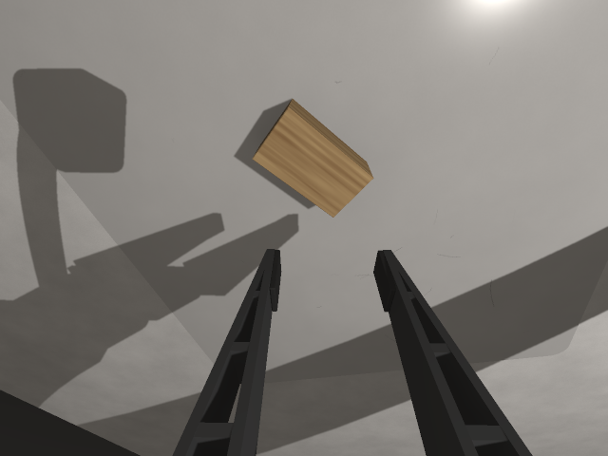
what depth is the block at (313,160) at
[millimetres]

approximately 144 millimeters

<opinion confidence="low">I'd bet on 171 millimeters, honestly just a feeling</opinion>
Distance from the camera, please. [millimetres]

approximately 144 millimeters

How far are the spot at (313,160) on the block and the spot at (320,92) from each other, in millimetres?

approximately 39 millimeters

